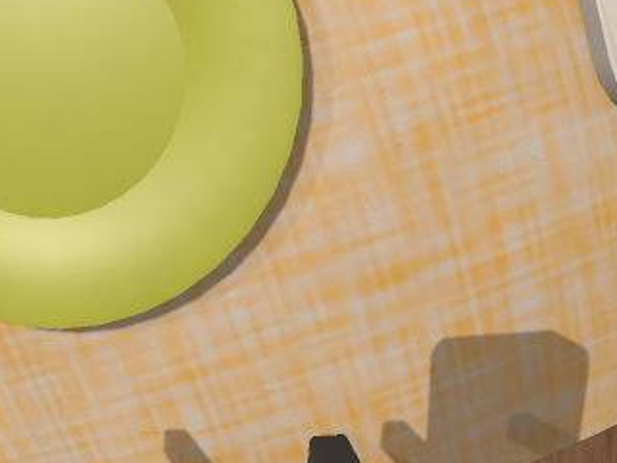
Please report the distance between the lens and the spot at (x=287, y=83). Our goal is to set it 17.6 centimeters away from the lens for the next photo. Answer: 21.9 centimeters
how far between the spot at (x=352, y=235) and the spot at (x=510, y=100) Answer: 8.3 centimeters
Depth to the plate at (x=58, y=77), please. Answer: 21.8 centimeters
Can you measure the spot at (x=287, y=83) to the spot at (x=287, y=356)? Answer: 10.8 centimeters
